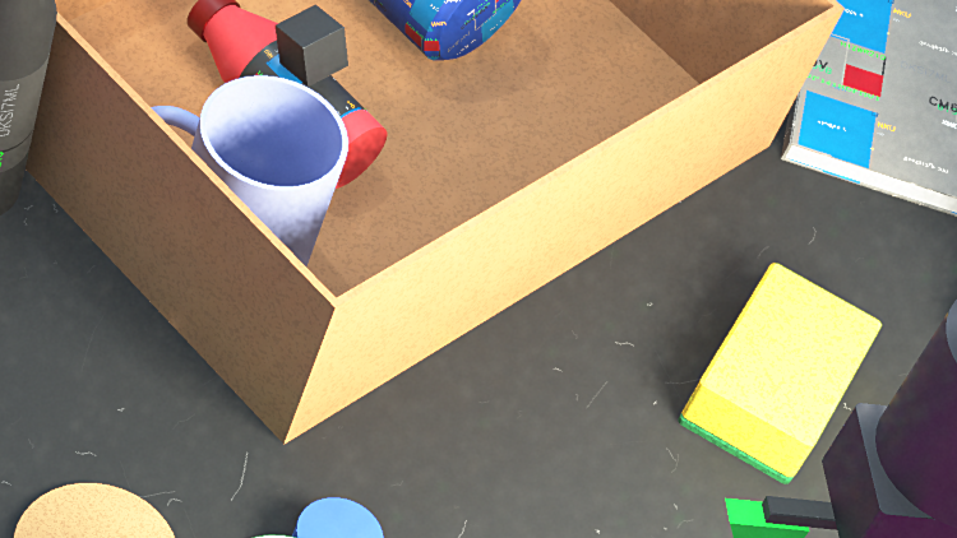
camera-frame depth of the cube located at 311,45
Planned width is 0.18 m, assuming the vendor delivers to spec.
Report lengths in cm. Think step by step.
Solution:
True span ≈ 4.2 cm
Edge pixels: (279, 61), (344, 29)
Apparent span = √((344 - 279)² + (61 - 29)²) = 72 px
Focal length ≈ 2730 px
Depth = focal length · true span / apparent span = 2730 · 4.2 / 72 = 159.2 cm
